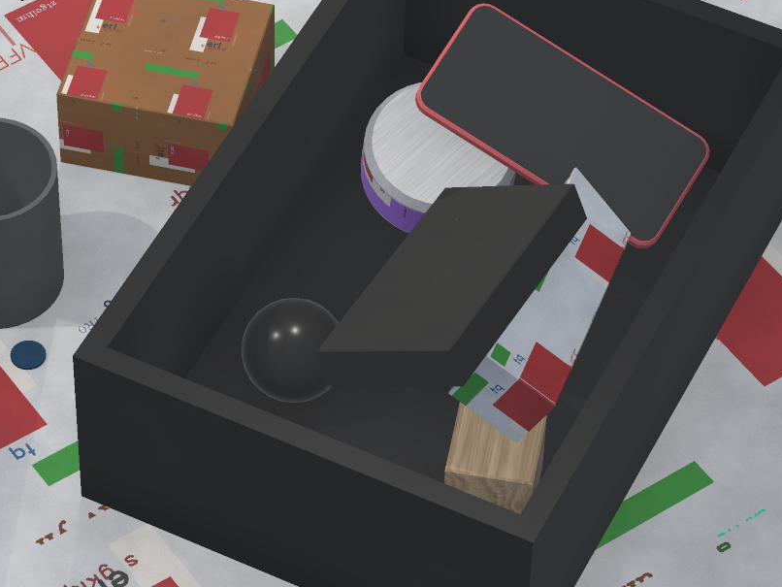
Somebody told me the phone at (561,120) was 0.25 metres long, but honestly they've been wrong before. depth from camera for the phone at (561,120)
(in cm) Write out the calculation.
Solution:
Actual span ≈ 15.3 cm
Opposite edges: (443, 50), (681, 200)
Span in the image = √((681 − 443)² + (200 − 50)²) = 281 px
Focal length ≈ 3980 px
Depth = focal length × actual span ÷ span in the image = 3980 × 15.3 ÷ 281 = 216.7 cm
